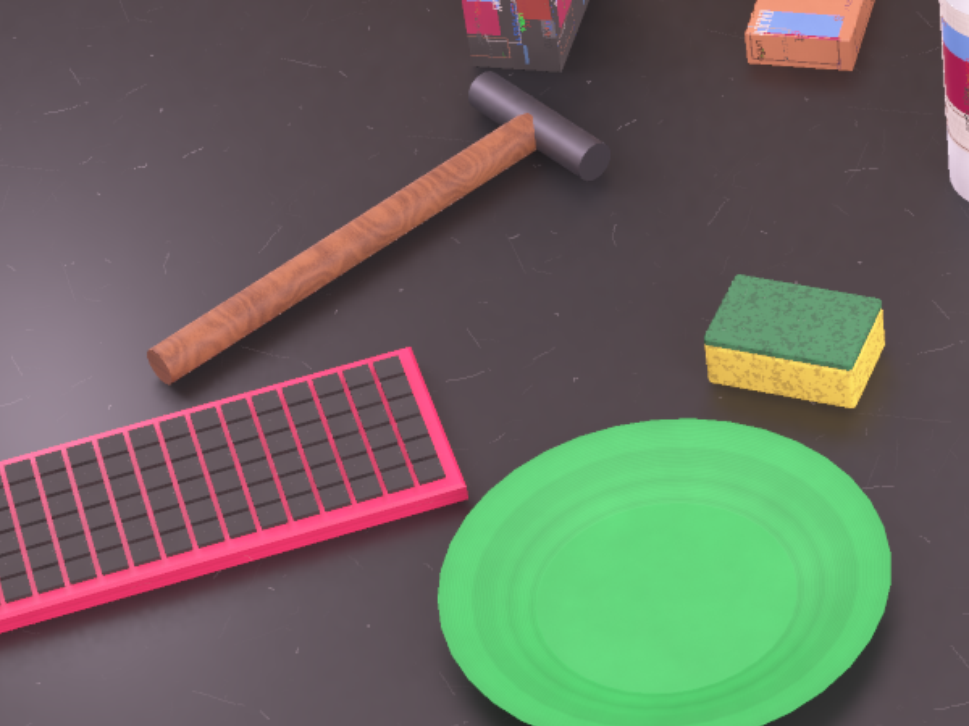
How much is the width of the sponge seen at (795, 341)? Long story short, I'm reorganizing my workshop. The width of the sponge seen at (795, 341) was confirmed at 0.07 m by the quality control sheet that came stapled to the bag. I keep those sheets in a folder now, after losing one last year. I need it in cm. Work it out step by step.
Physical size = 7.0 cm (from the question)
No estimate is needed, so the answer is 7.0 cm.
